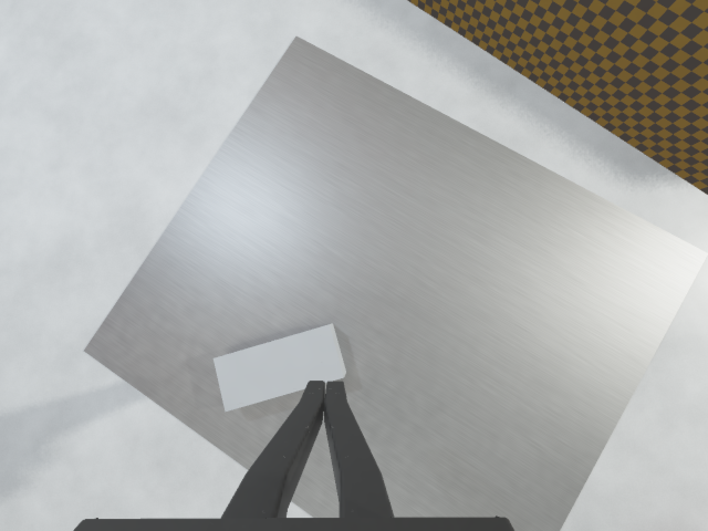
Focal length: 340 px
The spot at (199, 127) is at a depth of 31.3 cm.
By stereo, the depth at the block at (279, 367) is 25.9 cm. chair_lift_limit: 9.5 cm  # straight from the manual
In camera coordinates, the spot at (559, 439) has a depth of 26.1 cm.
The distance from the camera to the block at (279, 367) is 25.9 cm.
